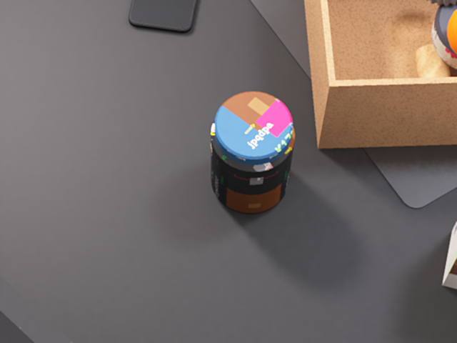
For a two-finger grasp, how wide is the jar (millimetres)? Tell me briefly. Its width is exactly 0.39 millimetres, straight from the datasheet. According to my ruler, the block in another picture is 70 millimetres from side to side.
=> 0.39 millimetres can't be right. It looks like about 76 millimetres.
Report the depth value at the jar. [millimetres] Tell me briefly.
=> Its depth is about 975 millimetres.
